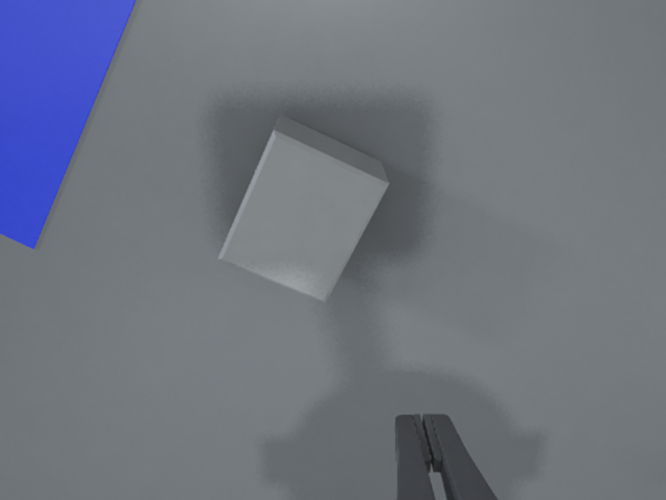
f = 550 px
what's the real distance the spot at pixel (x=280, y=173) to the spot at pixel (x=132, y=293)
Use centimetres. 6.3
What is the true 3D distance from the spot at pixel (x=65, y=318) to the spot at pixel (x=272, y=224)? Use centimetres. 7.4
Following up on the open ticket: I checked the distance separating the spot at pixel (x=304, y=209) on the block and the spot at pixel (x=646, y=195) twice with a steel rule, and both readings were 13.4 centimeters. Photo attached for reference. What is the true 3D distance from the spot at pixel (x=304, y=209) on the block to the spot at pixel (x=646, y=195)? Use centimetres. 13.4
